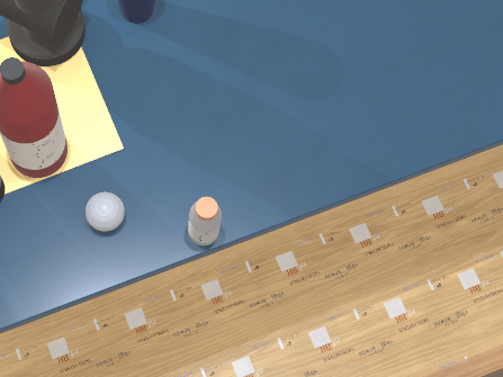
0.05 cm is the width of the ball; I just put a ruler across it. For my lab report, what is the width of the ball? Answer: That 0.05 cm doesn't fit this picture. I'd estimate 0.05 m.
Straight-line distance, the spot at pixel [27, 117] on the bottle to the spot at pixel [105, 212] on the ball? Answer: 0.22 m
